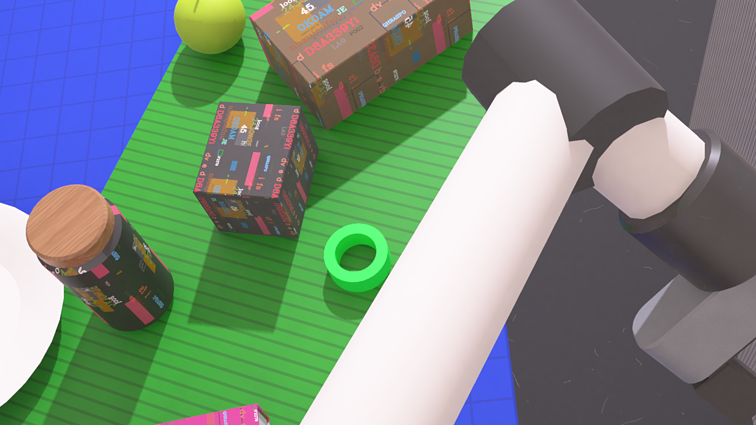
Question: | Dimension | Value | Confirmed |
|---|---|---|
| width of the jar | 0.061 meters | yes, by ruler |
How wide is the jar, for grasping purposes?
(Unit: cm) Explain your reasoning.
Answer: Real size = 6.1 cm (as stated)
There's nothing to calculate: the width is 6.1 cm.
